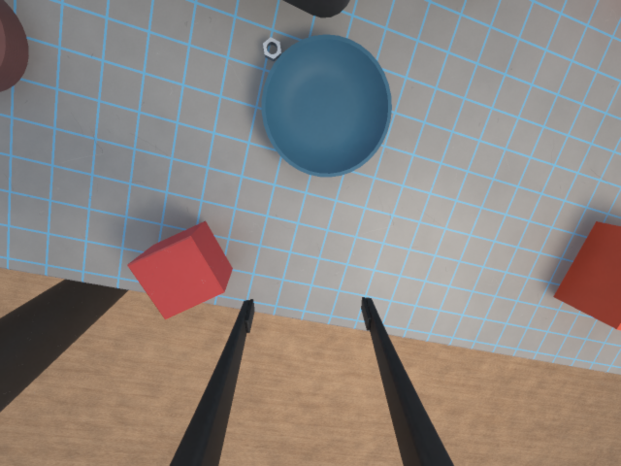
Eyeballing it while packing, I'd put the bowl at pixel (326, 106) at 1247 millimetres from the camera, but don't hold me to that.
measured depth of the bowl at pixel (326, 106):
240 millimetres.
